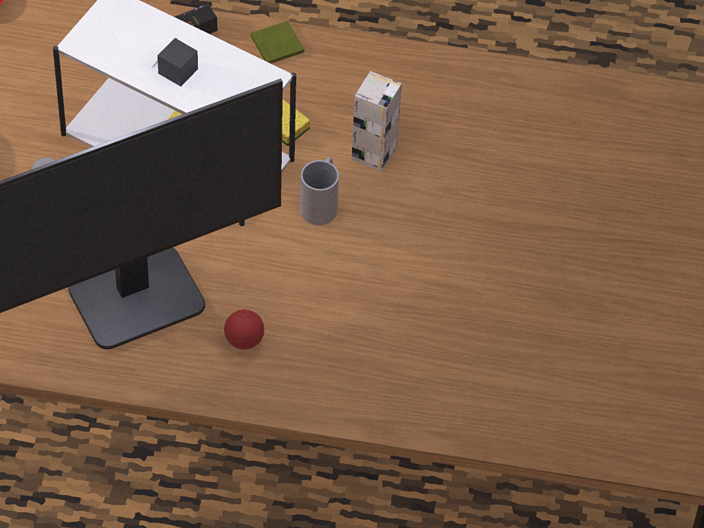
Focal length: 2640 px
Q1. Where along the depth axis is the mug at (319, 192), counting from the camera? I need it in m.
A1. 4.95 metres

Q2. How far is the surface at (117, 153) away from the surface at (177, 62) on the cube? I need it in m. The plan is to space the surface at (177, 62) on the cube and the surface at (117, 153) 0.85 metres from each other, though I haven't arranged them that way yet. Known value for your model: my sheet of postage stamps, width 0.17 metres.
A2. 0.37 metres

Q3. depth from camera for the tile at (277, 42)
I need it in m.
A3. 5.28 metres

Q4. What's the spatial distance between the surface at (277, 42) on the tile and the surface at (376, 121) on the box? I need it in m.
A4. 0.39 metres

